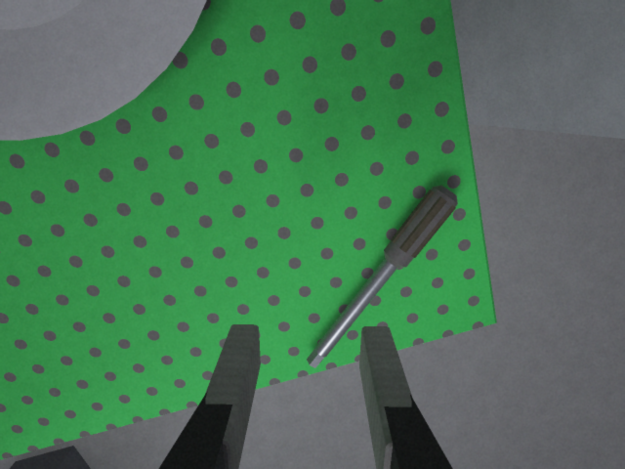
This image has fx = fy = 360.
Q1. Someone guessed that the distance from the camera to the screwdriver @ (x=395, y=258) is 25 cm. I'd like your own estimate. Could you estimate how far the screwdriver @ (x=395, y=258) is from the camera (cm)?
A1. ~19 cm

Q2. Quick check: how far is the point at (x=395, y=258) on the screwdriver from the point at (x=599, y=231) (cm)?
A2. ~126 cm

